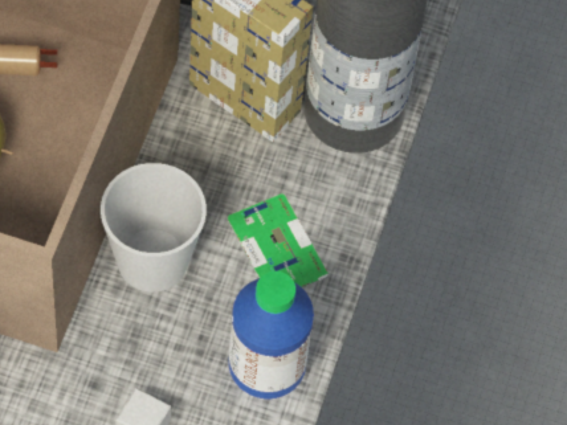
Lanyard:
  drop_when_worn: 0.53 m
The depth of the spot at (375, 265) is 2.99 m.
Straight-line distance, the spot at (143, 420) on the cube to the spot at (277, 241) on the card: 0.21 m.
